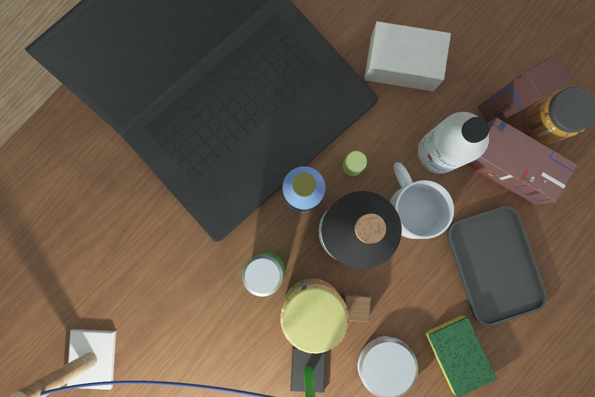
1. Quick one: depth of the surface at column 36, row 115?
0.925 m
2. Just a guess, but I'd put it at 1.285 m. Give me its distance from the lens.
0.925 m
